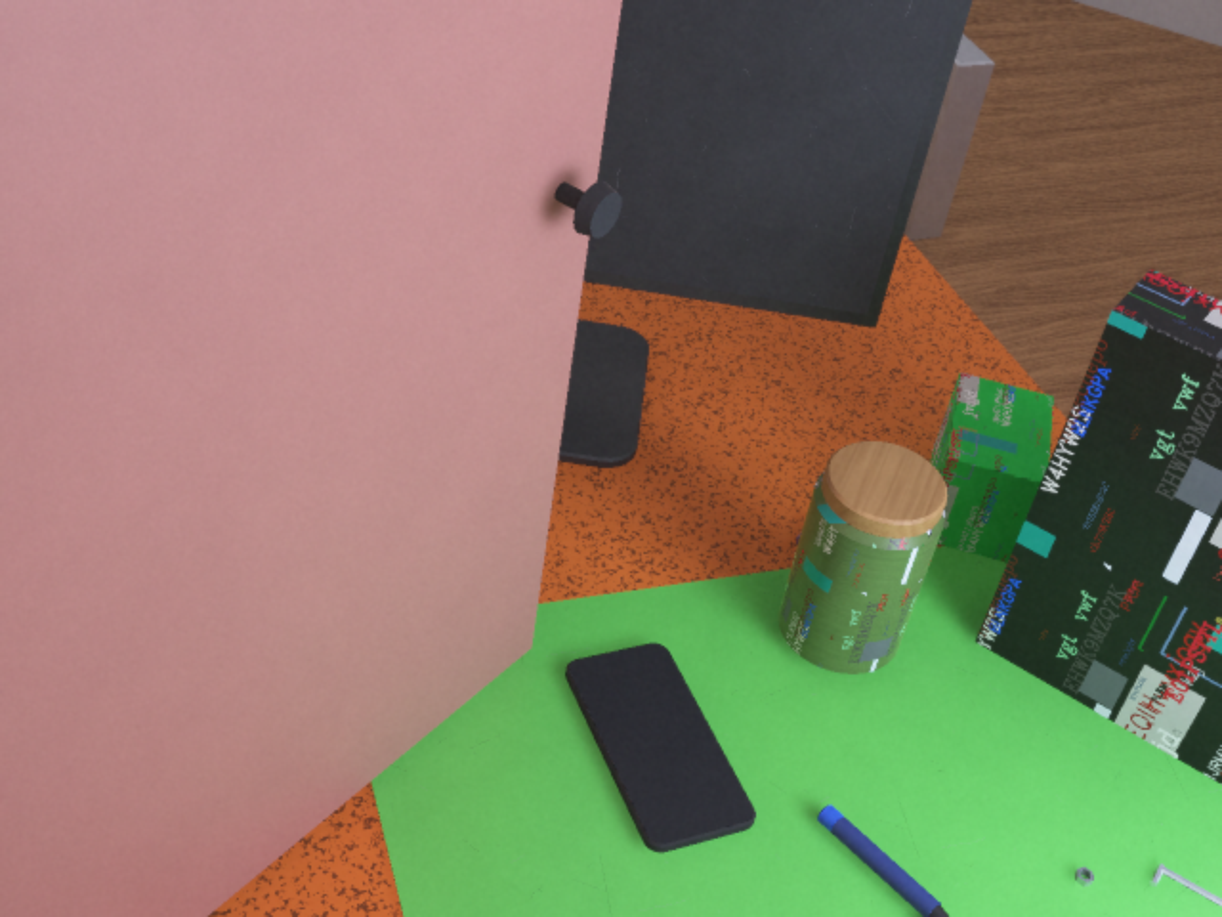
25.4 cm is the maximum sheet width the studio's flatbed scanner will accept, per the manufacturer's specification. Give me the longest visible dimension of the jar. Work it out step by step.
Distance from the camera ≈ 100.9 cm
Edge pixels: (824, 668), (899, 445)
Apparent size = √((899 - 824)² + (668 - 445)²) = 235 px
Focal length ≈ 1570 px
True size = distance from the camera · apparent size / focal length = 100.9 · 235 / 1570 = 15.1 cm
